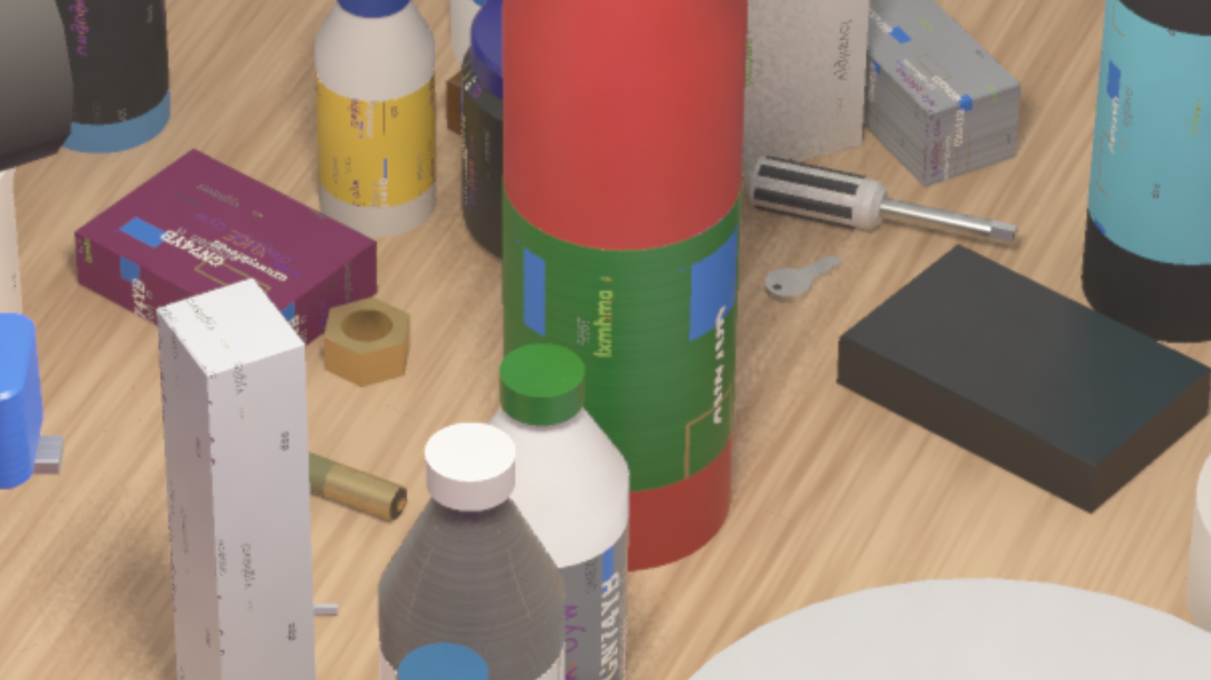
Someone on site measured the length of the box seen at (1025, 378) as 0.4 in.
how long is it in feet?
About 0.4 ft, going by the photo. Is 0.4 in a typo?

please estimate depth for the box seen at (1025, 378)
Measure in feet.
6.7 ft from the camera.

